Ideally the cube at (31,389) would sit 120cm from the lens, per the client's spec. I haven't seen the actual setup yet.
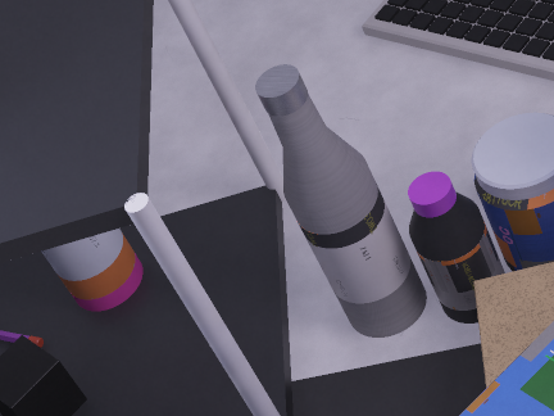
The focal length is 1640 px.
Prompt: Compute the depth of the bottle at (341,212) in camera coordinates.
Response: 108.9cm

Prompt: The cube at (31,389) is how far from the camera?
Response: 118.9cm

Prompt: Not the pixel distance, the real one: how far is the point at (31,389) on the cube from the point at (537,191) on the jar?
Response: 38.8cm

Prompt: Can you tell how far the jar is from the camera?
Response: 108.5cm

